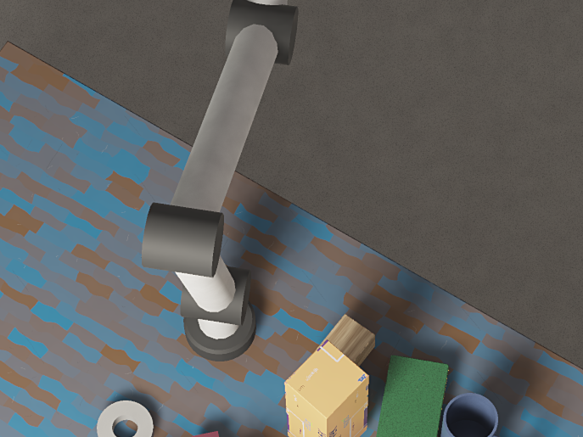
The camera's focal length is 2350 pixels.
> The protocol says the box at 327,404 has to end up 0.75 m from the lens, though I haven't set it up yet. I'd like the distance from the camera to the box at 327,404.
about 2.72 m
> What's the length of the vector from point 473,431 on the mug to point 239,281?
about 0.35 m
